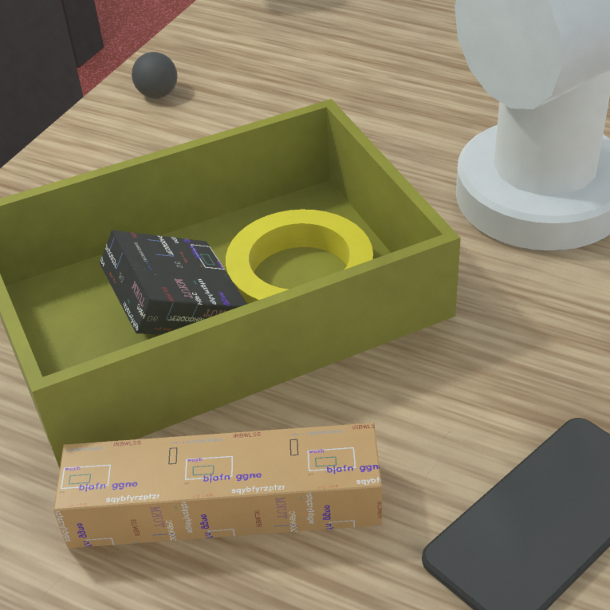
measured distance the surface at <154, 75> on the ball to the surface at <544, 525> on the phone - 0.57 m.
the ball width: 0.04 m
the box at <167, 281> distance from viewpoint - 0.71 m.
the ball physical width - 0.04 m.
